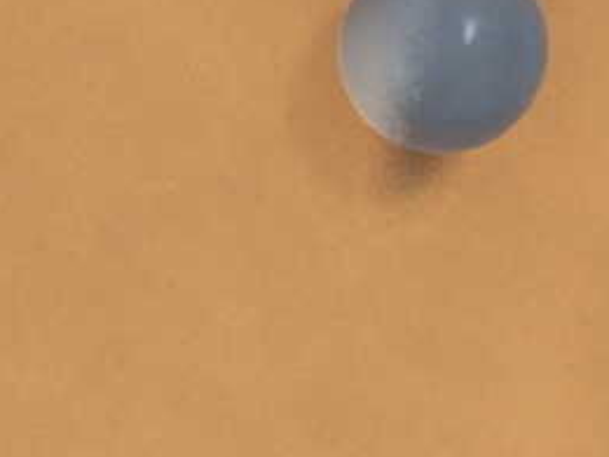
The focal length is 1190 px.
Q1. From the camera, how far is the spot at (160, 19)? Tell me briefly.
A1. The z-distance from the camera to the spot at (160, 19) is 17.5 cm.

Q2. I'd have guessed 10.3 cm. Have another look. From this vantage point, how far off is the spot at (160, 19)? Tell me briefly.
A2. Seen from the camera, the spot at (160, 19) lies at a depth of 17.5 cm.

